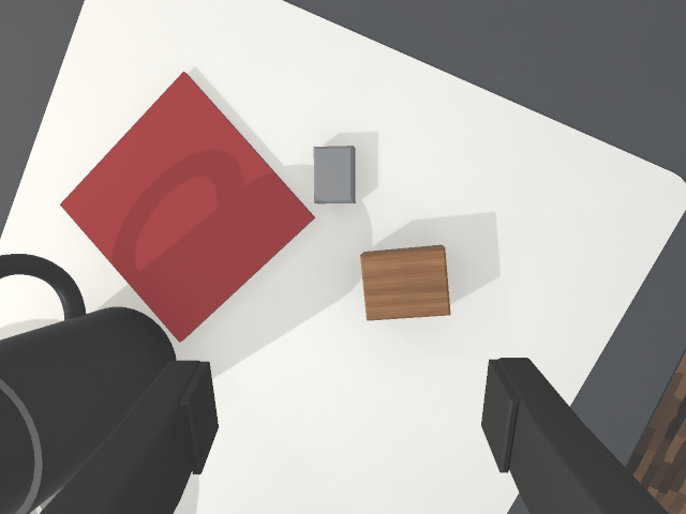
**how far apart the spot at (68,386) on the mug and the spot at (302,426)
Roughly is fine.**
12cm

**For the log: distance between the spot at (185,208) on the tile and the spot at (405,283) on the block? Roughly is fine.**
12cm

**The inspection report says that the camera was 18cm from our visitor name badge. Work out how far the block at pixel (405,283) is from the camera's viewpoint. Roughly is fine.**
21cm

